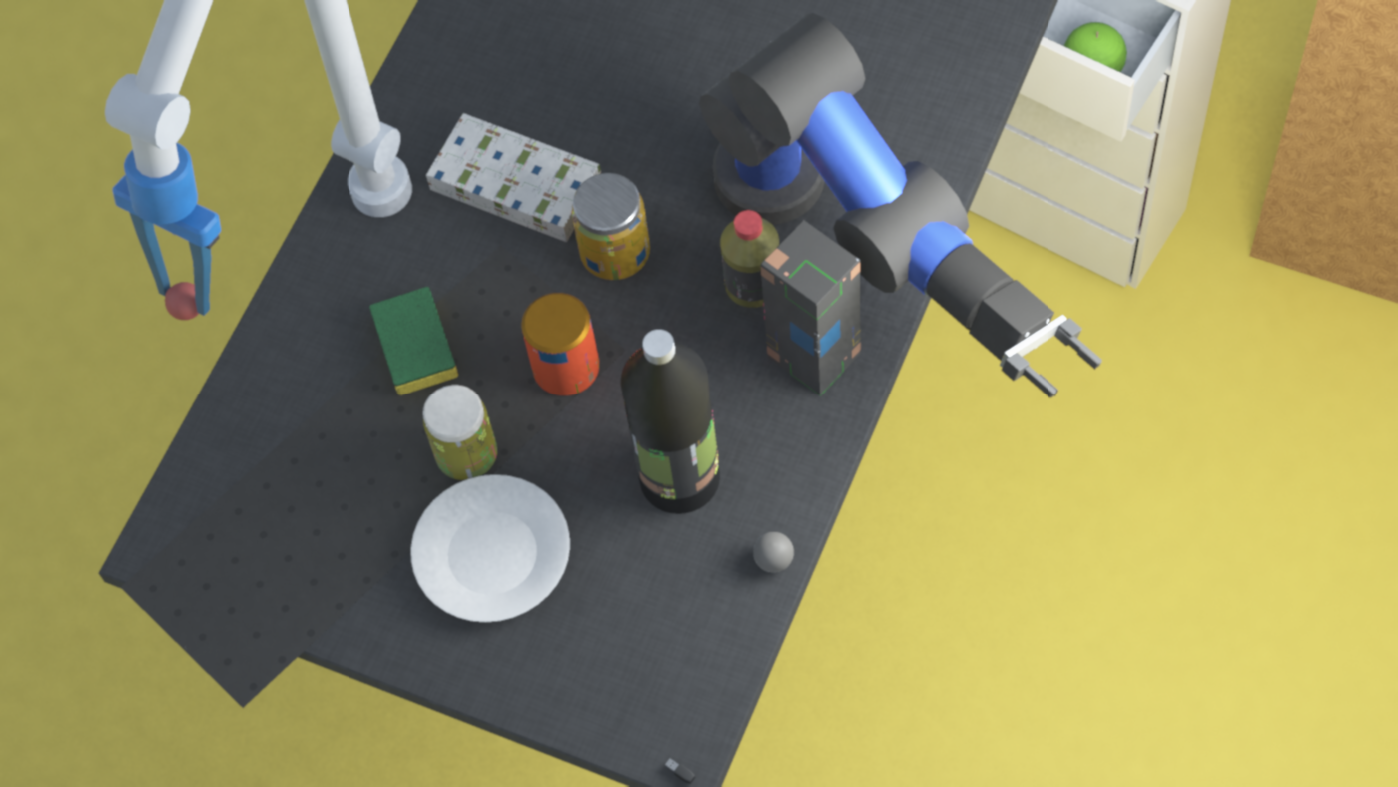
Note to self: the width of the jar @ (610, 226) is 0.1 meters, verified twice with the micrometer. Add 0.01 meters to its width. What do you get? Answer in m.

0.11 meters

